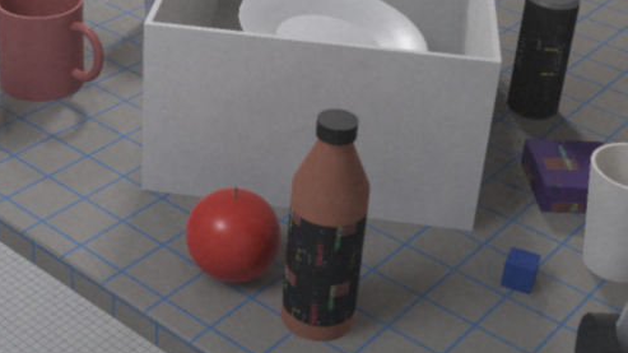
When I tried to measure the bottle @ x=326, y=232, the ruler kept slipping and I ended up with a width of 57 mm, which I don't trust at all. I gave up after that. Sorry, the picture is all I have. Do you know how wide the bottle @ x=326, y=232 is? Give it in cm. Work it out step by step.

Depth ≈ 86.5 cm
Edges: (289, 221), (364, 228)
Size in pixels = √((364 − 289)² + (228 − 221)²) = 75 px
Focal length ≈ 1170 px
Physical size = depth × size in pixels / focal length = 86.5 × 75 / 1170 = 5.5 cm
